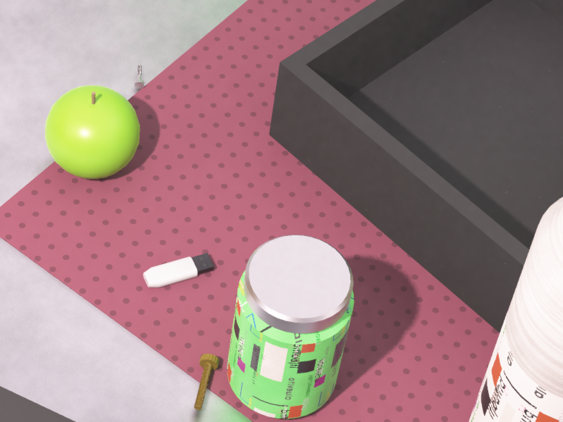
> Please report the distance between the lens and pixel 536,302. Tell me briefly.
Depth: 91.9 cm.
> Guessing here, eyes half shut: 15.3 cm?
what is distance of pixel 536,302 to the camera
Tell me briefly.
Around 91.9 cm.
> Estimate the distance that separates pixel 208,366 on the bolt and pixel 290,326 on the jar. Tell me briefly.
~10.7 cm
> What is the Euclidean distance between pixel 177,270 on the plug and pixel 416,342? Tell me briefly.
Somewhere around 16.2 cm.
